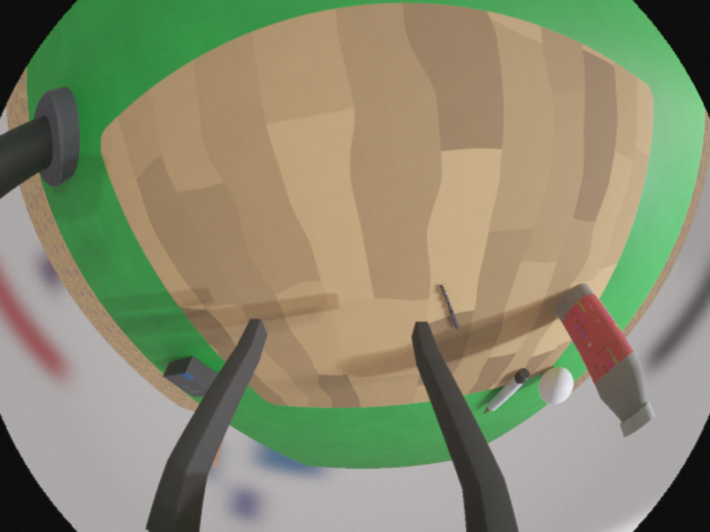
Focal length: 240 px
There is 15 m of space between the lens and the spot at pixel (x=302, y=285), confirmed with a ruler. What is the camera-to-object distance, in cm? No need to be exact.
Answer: It looks closer to 15 cm, so I'd double-check that 15 m.
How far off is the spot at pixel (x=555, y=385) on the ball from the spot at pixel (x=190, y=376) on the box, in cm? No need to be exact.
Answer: 47 cm
